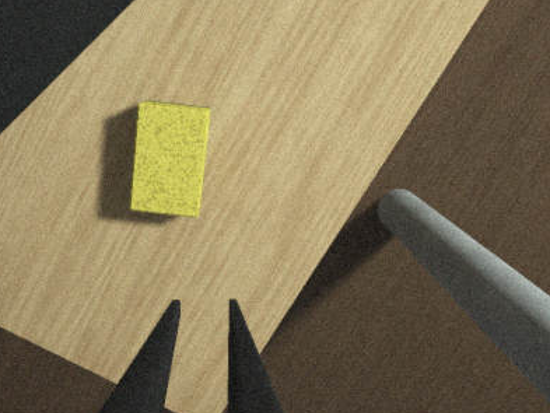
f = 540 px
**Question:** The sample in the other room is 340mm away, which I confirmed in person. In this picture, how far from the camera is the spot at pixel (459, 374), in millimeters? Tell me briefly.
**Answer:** 1327mm.

